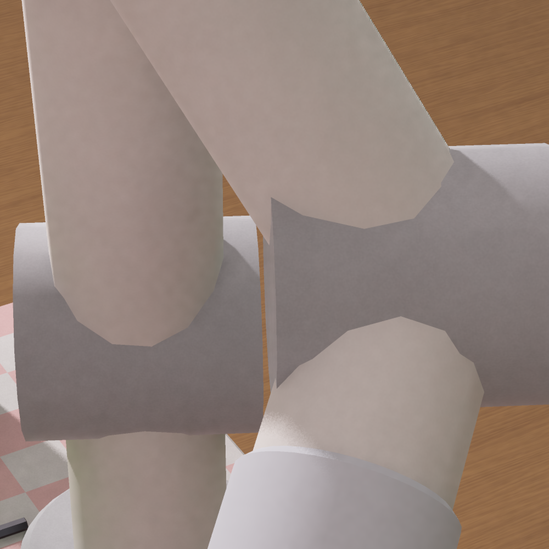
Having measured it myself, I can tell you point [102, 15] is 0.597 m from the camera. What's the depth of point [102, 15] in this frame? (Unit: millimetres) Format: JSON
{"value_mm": 597}

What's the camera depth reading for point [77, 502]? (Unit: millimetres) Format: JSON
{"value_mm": 778}

